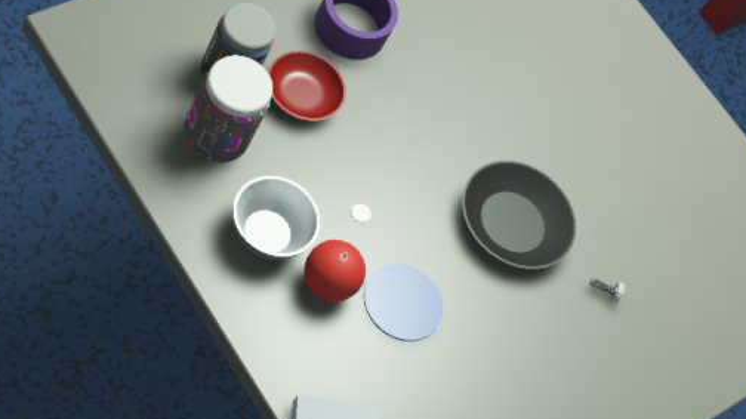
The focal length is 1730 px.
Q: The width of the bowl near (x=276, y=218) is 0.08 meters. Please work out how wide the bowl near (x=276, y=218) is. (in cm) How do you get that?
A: Actual span ≈ 8.0 cm (as stated)
There's nothing to calculate: the width is 8.0 cm.
